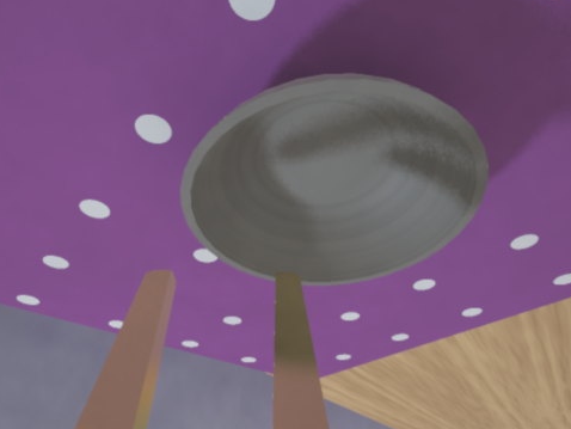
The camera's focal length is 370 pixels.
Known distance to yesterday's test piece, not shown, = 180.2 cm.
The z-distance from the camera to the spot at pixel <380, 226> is 14.8 cm.
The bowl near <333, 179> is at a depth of 14.2 cm.
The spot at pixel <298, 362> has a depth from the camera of 9.6 cm.
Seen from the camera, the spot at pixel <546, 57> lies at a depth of 11 cm.
